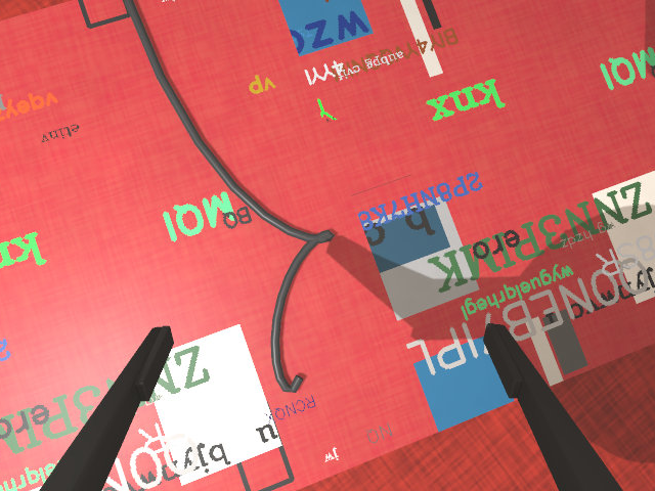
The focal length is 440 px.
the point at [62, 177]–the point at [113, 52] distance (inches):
3
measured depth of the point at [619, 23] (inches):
10.6
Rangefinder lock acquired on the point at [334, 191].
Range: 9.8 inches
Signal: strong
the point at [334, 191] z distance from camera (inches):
9.8
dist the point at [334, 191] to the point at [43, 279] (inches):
6.5
